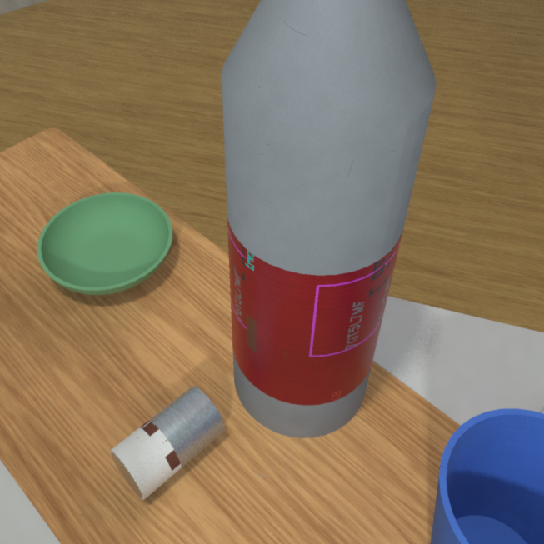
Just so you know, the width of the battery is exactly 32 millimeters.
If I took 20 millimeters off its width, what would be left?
12 millimeters
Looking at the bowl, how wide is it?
approximately 105 millimeters
